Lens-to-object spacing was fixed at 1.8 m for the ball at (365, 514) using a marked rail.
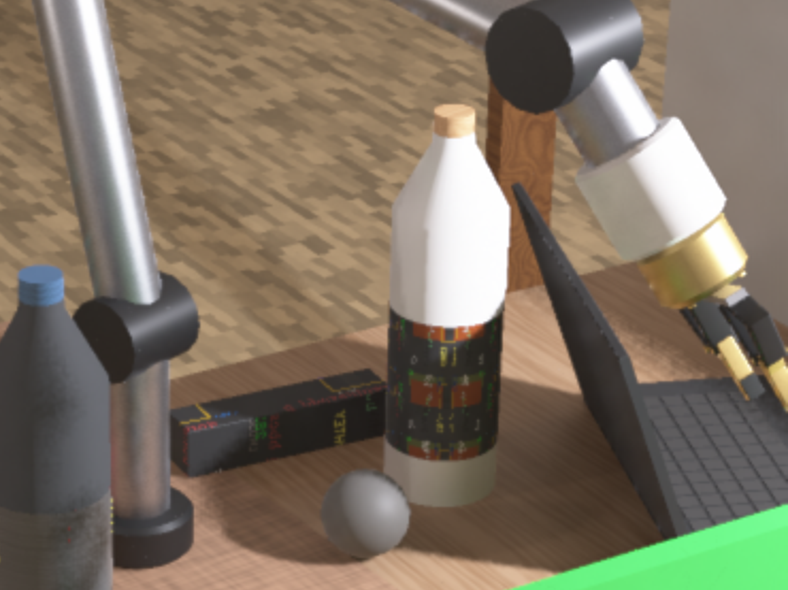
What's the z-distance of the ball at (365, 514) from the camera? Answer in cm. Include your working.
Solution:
Distance from the camera = 180.0 cm (given)
So the depth is 180.0 cm.
